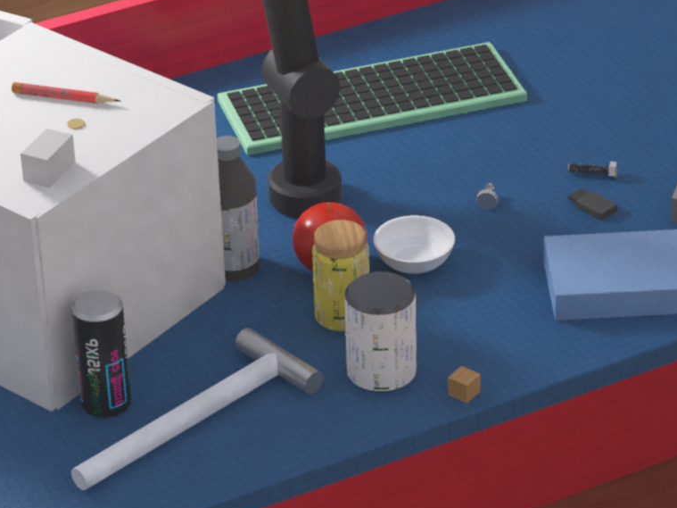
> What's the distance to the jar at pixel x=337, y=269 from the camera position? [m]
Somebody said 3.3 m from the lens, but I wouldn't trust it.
2.93 m
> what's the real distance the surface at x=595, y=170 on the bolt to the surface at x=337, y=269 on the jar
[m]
0.43 m
